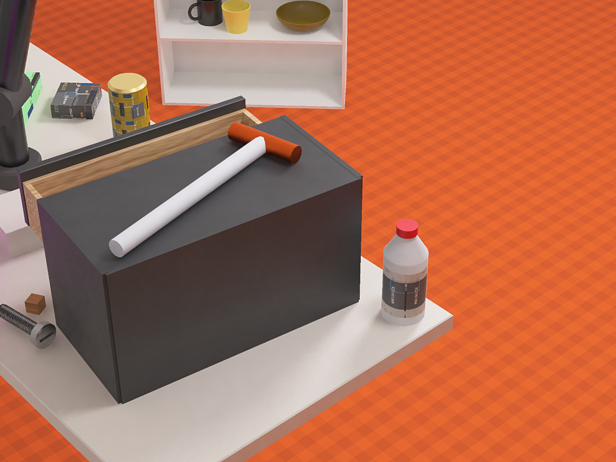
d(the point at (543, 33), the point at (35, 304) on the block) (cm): 282
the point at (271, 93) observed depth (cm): 392
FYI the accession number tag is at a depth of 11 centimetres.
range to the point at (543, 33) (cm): 426
